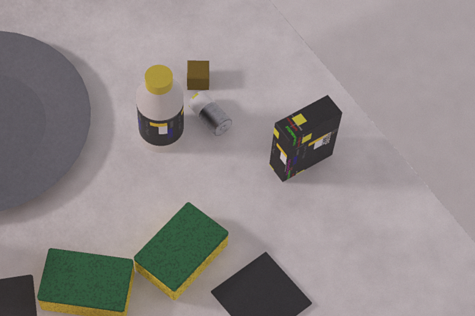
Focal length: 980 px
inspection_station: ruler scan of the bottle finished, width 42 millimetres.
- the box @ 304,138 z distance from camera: 867 millimetres
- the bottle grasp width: 42 millimetres
